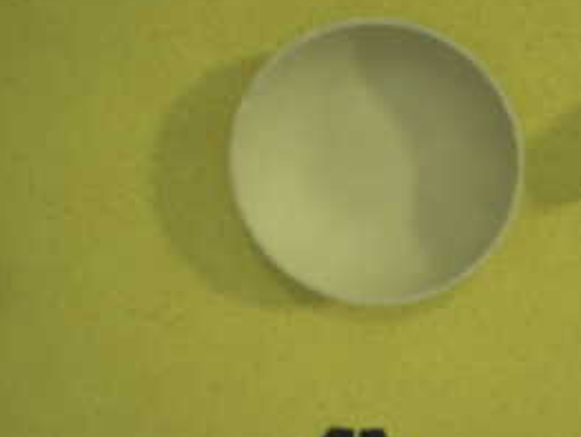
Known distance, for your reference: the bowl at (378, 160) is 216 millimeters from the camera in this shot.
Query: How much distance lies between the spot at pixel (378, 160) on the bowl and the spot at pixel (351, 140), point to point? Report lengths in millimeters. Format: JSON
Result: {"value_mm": 12}
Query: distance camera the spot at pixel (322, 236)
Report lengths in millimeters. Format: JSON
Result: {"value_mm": 225}
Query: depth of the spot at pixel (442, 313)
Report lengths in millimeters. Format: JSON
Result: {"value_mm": 233}
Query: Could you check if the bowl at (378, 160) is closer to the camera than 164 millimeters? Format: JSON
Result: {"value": false}
